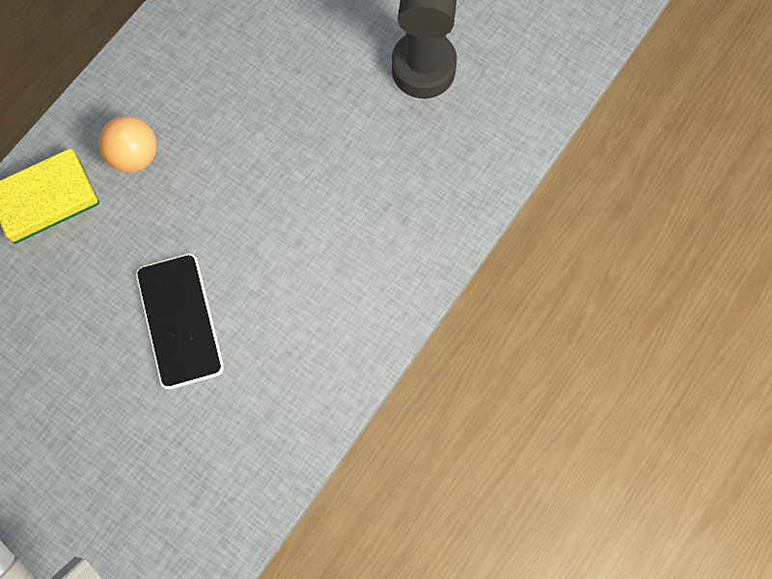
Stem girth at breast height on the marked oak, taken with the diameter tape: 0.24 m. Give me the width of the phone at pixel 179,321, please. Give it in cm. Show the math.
Depth ≈ 106.6 cm
Opposite edges: (148, 329), (210, 313)
Span in pixels = √((210 - 148)² + (329 - 313)²) = 64 px
Focal length ≈ 920 px
Real span = depth · span in pixels / focal length = 106.6 · 64 / 920 = 7.4 cm
